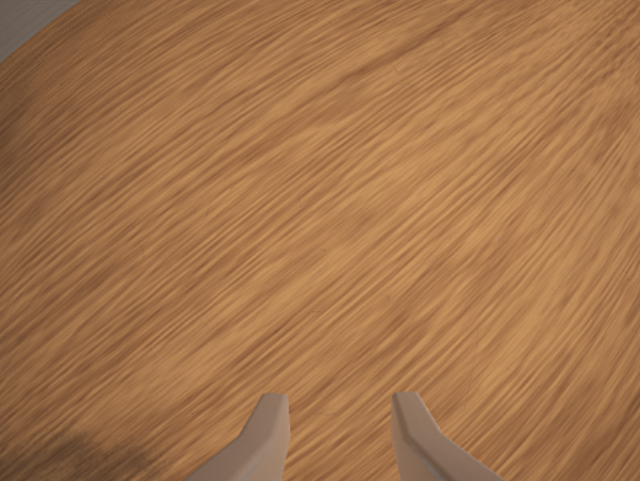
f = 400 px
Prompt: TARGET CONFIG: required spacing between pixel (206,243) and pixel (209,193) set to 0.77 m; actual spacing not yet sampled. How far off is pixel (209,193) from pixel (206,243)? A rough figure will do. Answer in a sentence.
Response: Measured in 3D, the distance from pixel (206,243) to pixel (209,193) is 0.03 m.

